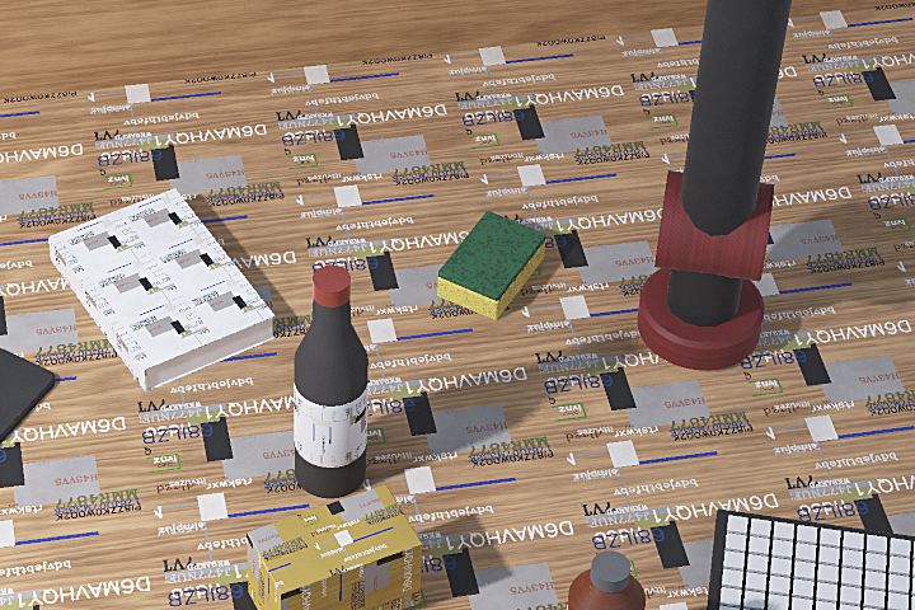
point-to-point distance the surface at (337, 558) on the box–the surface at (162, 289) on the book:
38 centimeters
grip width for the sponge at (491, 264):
7 centimeters
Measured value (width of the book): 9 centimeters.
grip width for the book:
9 centimeters
